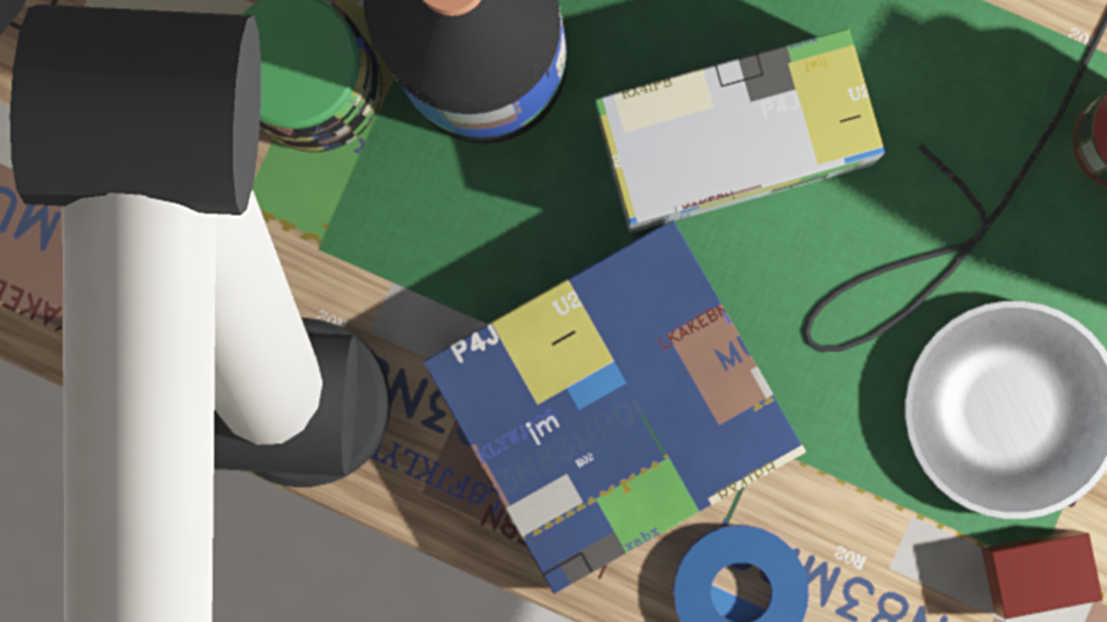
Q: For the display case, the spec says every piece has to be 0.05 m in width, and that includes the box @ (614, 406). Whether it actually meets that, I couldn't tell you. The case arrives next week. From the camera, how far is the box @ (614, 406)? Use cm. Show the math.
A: True span ≈ 14.8 cm
Edge pixels: (487, 478), (739, 335)
Span in the image = sqrt((739 - 487)^2 + (478 - 335)^2) = 290 px
Focal length ≈ 2980 px
Depth = focal length * true span / span in the image = 2980 * 14.8 / 290 = 152.1 cm
